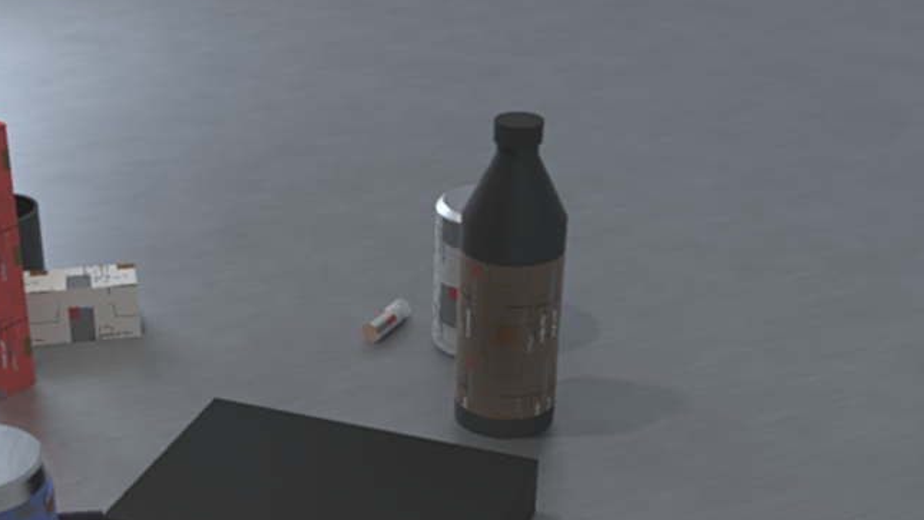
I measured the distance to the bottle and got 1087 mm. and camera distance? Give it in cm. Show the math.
Distance = 108.7 cm, as given
No estimate is needed, so the answer is 108.7 cm.
